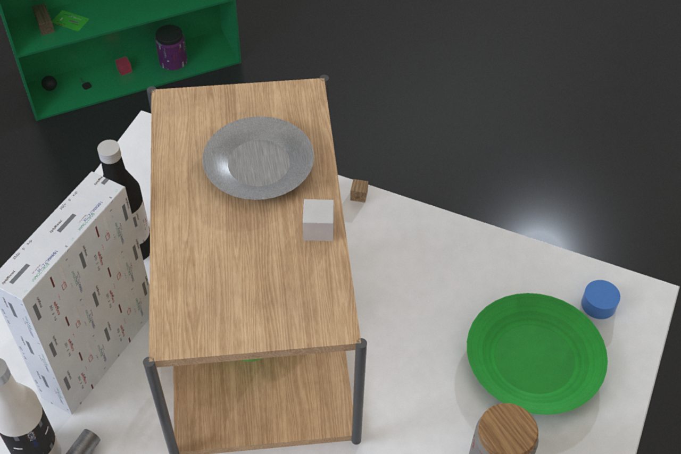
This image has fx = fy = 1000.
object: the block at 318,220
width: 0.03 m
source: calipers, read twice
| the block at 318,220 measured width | 0.03 m |
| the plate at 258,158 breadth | 0.12 m |
